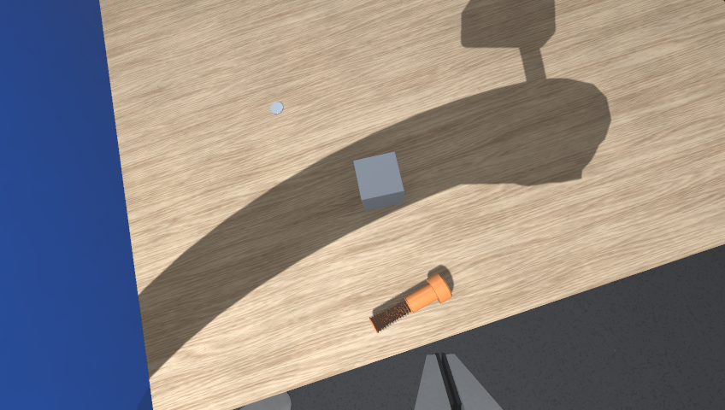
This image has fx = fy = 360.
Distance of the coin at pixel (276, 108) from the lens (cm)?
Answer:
49.9cm
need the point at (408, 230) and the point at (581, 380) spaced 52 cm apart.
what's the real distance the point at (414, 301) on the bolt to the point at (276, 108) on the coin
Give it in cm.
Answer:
31.7cm
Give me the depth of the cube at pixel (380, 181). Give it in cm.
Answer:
40.5cm
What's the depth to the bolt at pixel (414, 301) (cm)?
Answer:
39cm
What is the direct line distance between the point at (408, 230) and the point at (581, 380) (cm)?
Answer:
91.3cm
